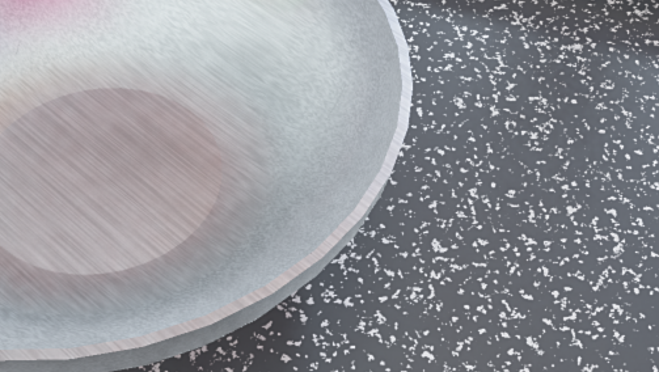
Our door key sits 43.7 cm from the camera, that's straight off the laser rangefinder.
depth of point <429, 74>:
40.1 cm
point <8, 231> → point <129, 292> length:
4.6 cm
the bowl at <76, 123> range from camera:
37.7 cm
